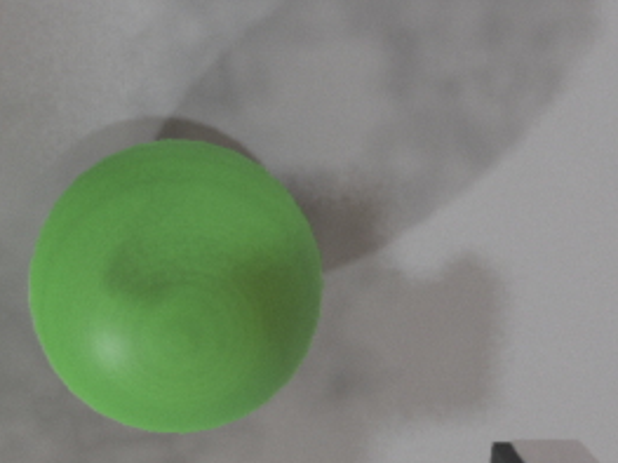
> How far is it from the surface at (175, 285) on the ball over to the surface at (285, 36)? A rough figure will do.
0.05 m
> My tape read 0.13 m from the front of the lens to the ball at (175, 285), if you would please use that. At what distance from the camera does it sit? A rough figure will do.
0.13 m
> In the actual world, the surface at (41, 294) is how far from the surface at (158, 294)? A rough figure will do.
0.02 m
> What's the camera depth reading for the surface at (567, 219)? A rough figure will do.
0.18 m
